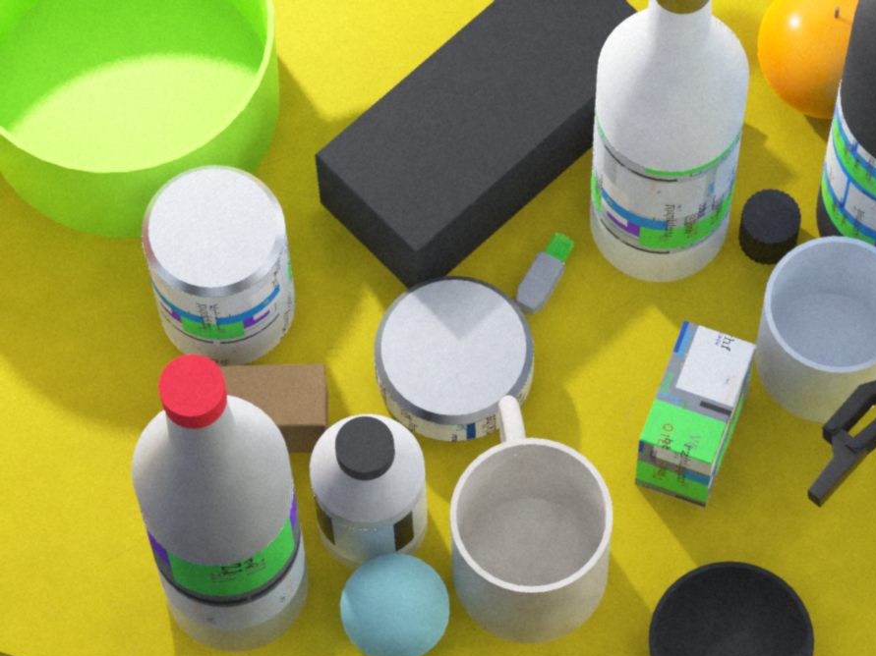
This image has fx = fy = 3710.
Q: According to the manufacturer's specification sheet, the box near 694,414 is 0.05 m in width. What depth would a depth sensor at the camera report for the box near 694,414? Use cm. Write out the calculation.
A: Real size = 5.0 cm, as given
Endpoints: (655, 399), (733, 428)
Apparent size = sqrt((733 - 655)^2 + (428 - 399)^2) = 83 px
Depth = focal length * real size / apparent size = 3710 * 5.0 / 83 = 223.5 cm
